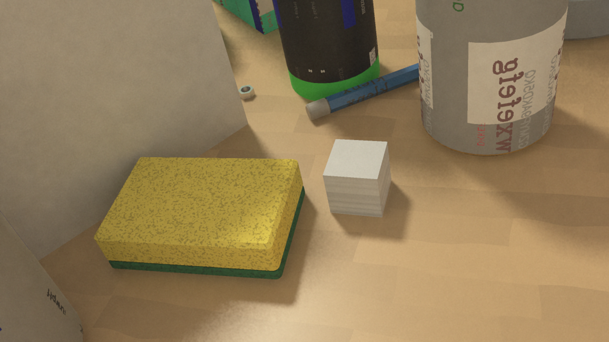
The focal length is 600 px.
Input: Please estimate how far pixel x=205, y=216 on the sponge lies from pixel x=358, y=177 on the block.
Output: approximately 7.9 cm
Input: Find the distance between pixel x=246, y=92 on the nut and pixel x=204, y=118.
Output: approximately 5.3 cm
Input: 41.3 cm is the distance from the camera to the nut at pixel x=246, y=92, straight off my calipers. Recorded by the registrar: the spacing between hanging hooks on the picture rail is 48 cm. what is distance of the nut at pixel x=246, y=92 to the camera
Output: 41.3 cm
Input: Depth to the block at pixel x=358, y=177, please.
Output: approximately 30 cm
